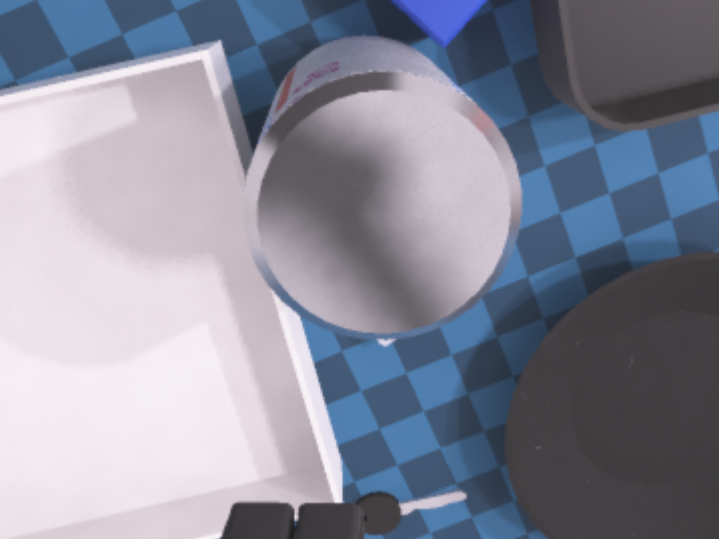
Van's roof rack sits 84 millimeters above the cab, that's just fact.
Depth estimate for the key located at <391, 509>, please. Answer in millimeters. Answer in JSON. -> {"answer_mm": 369}
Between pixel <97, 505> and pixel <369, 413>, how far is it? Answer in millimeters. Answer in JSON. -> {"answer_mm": 129}
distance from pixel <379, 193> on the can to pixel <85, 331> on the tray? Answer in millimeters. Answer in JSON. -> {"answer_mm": 179}
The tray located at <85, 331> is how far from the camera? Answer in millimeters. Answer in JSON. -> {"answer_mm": 330}
